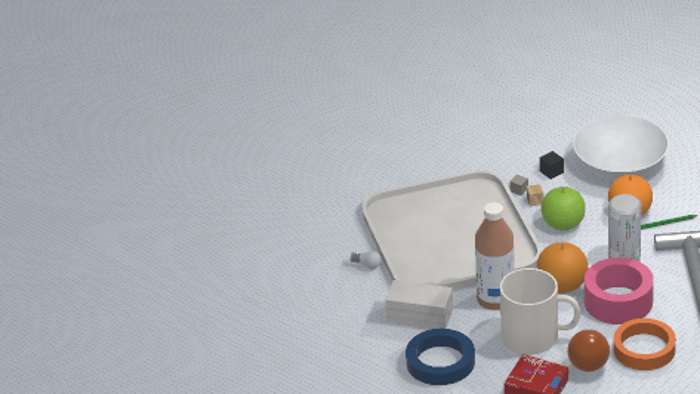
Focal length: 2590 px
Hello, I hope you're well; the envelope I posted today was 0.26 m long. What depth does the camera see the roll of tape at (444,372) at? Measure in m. Maybe 4.03 m.
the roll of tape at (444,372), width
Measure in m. Around 0.11 m, I'd say.
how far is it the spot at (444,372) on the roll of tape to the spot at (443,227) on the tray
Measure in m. They're about 0.39 m apart.
